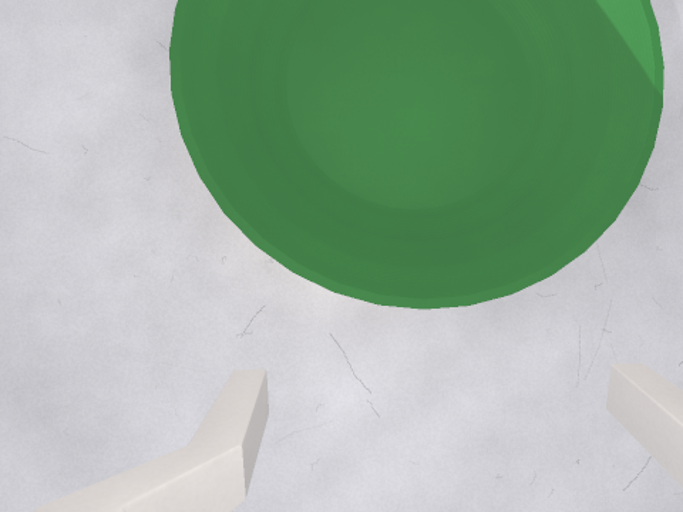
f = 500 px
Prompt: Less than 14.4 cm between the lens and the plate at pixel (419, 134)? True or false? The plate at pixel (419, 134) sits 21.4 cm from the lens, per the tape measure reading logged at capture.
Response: false

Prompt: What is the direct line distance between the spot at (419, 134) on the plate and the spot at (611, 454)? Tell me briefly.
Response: 15.7 cm

